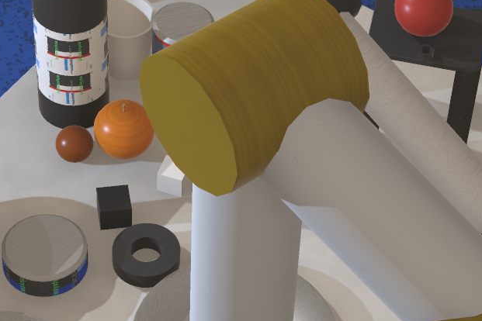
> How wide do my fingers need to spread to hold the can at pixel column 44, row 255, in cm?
8
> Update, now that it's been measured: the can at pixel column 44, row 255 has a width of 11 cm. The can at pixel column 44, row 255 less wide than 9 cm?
No
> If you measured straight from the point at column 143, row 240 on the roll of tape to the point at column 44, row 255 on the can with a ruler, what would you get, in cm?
14
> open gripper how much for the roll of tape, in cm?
9
